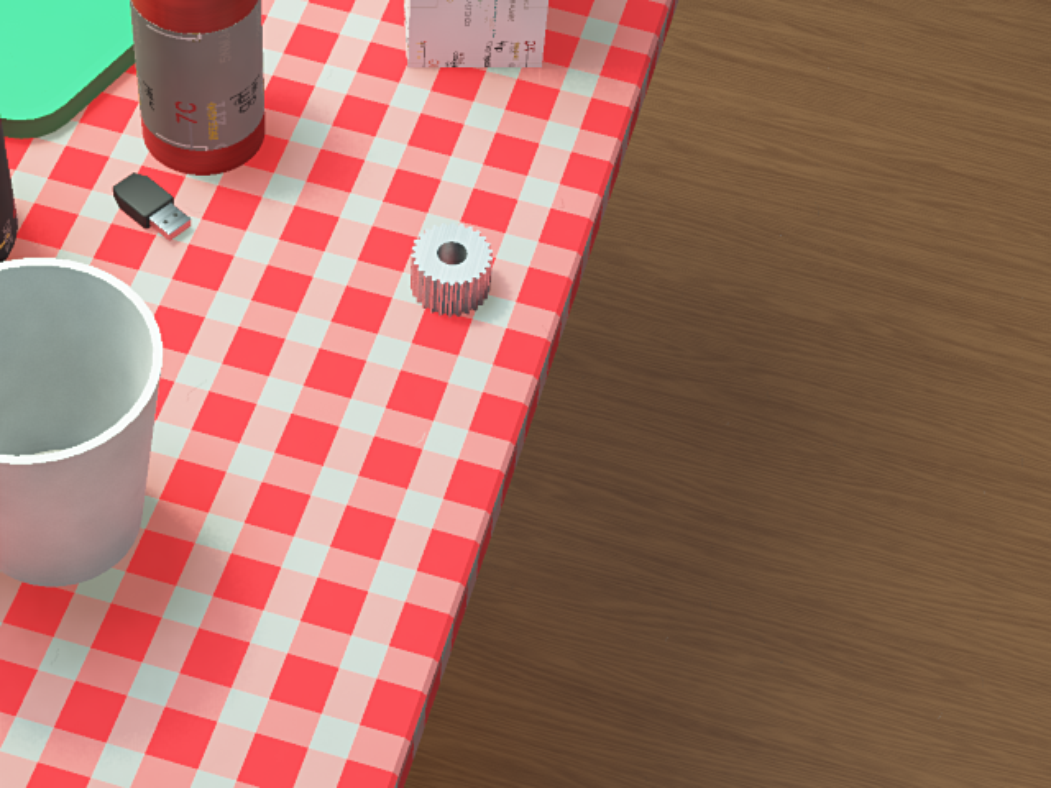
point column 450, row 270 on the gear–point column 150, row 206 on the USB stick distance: 4.9 inches
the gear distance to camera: 34.9 inches
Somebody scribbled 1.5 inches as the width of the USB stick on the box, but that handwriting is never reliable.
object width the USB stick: 0.7 inches
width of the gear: 1.2 inches
